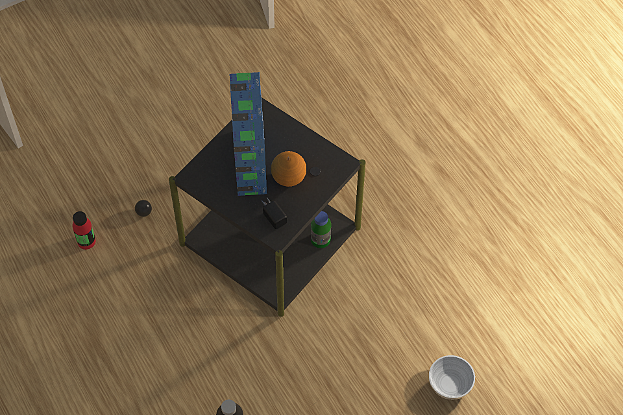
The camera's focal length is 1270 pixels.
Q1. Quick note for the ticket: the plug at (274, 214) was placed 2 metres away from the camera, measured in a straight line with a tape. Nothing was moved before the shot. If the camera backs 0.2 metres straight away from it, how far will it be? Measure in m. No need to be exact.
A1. 2.2 metres.

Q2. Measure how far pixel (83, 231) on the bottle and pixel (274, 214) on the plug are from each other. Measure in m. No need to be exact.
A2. Roughly 0.4 metres.

